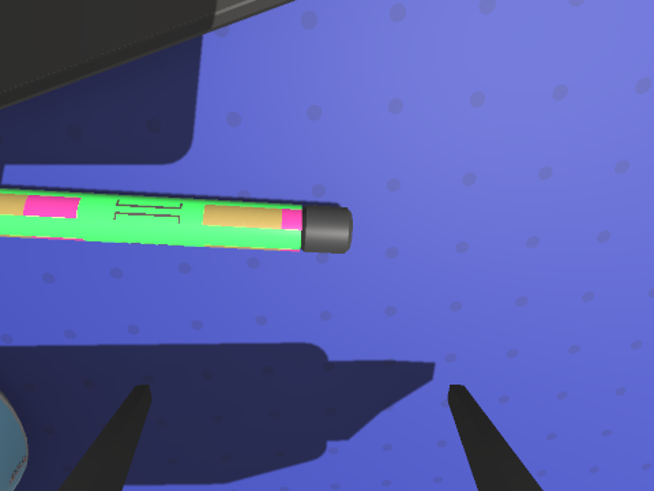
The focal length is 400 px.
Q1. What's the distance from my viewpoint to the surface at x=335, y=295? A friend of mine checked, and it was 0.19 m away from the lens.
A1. 0.19 m

